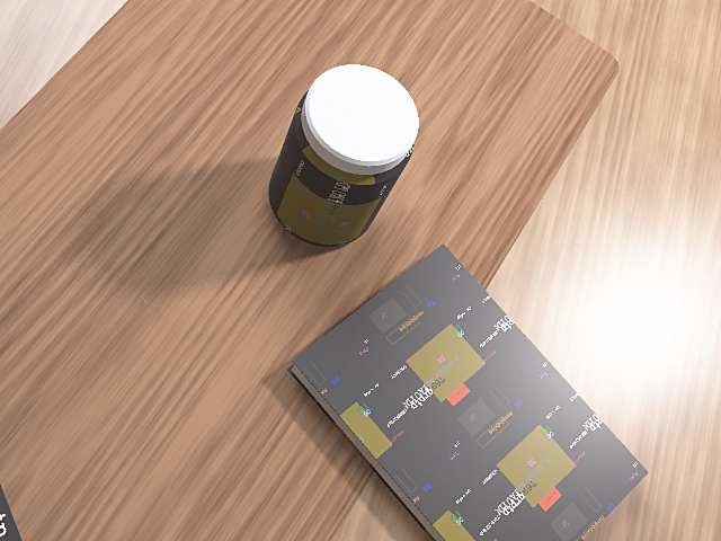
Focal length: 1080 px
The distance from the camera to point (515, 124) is 80.9 cm.
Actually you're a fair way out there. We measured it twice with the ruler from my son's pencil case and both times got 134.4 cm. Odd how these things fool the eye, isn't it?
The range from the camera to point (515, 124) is 134.4 cm.
